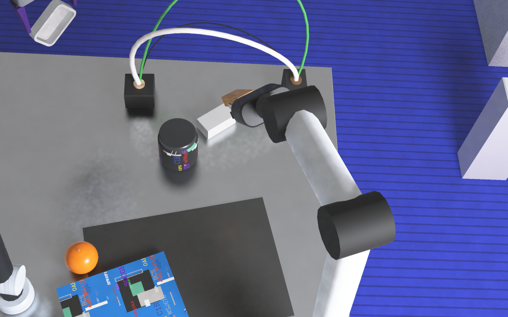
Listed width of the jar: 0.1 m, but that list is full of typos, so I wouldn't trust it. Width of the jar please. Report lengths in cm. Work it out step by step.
Distance from the camera ~ 154.5 cm
Opposite edges: (158, 144), (197, 144)
Span in pixels = 197 - 158 = 39 px
Focal length ~ 700 px
Actual span = distance from the camera * span in pixels / focal length = 154.5 * 39 / 700 = 8.6 cm
